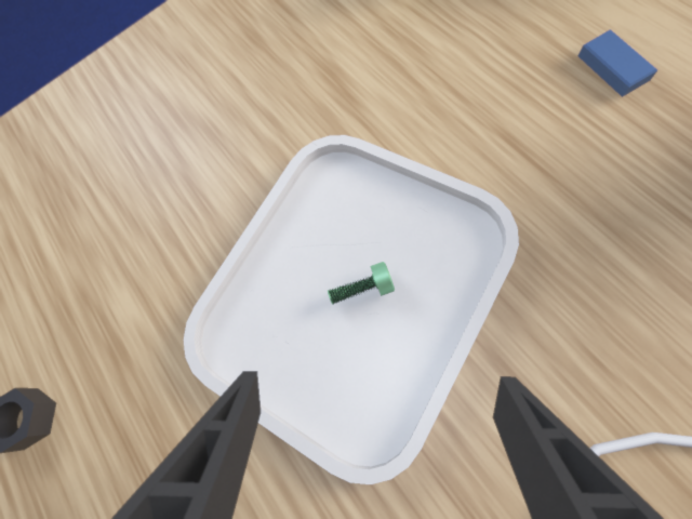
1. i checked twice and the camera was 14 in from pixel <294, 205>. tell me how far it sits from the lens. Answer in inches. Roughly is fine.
14 in
